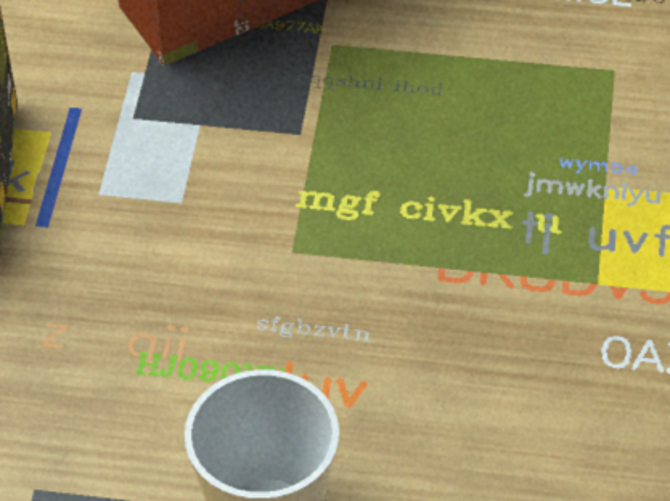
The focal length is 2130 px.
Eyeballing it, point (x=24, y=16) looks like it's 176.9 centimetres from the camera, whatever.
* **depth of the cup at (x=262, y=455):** 105.1 centimetres.
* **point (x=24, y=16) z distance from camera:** 127.6 centimetres.
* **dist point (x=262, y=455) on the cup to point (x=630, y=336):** 21.1 centimetres.
